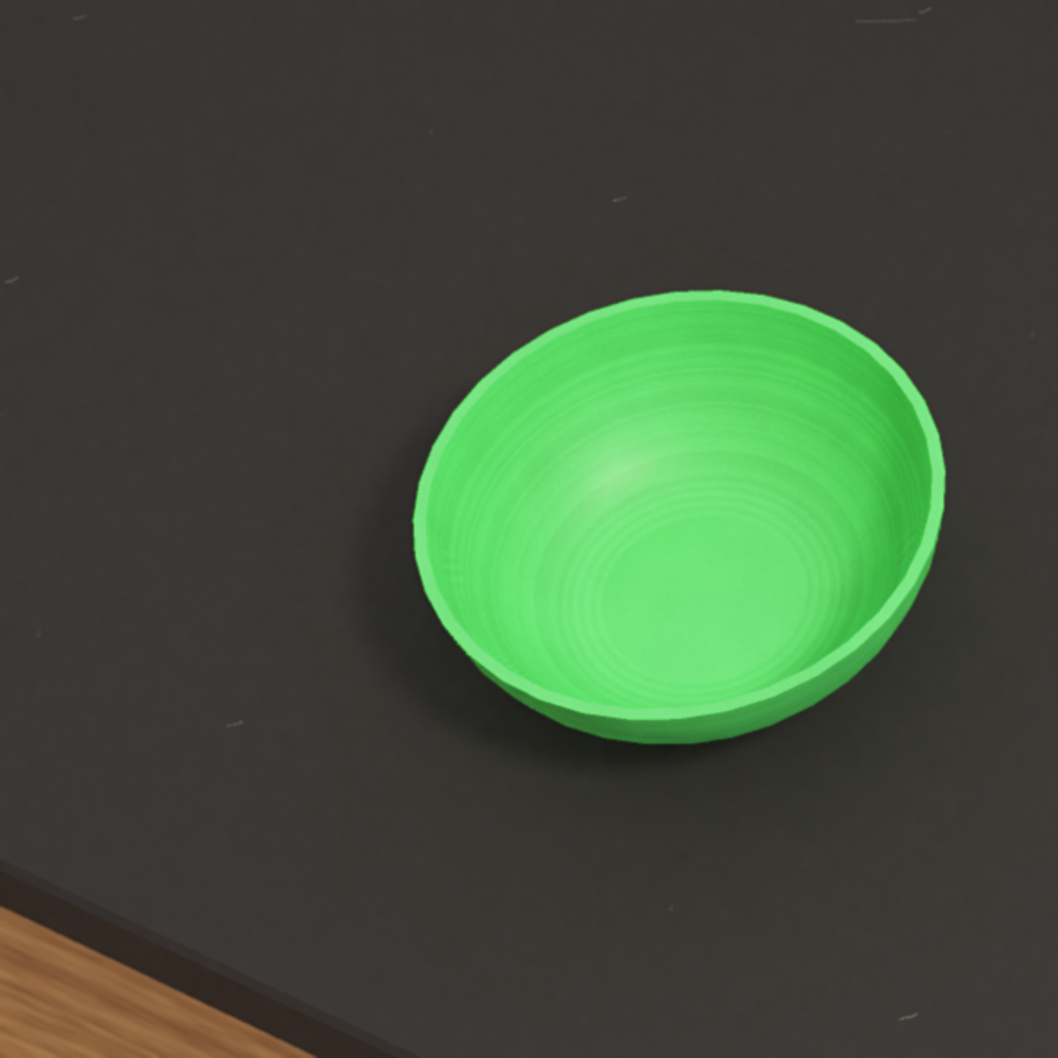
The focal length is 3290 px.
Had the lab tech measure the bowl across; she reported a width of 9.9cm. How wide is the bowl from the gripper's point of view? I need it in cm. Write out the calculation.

Real span ≈ 9.9 cm (your figure)
There's nothing to calculate: the width is 9.9 cm.
